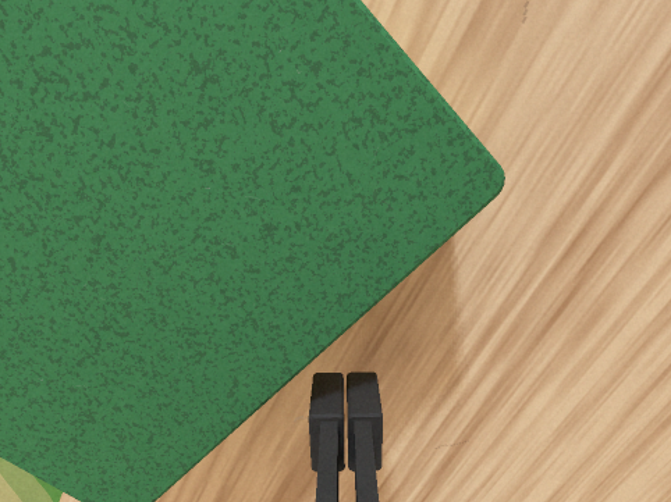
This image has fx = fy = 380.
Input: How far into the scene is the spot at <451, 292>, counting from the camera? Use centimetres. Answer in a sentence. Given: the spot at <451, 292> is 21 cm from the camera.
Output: The camera is 21 cm from the spot at <451, 292>.
